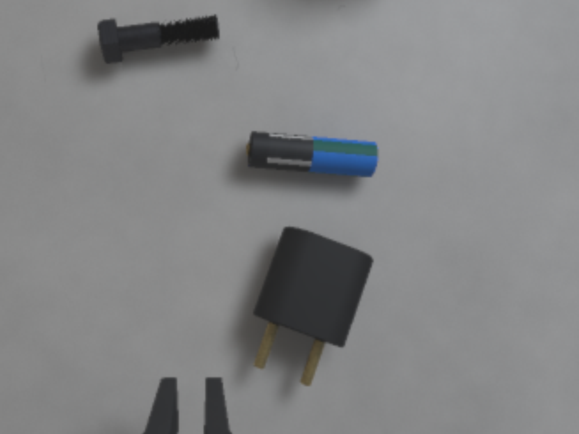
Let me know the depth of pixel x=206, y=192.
Depth: 0.222 m.
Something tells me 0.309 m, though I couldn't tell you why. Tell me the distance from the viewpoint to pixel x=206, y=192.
It's 0.222 m away.
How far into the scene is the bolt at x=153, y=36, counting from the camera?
About 0.213 m from the camera.
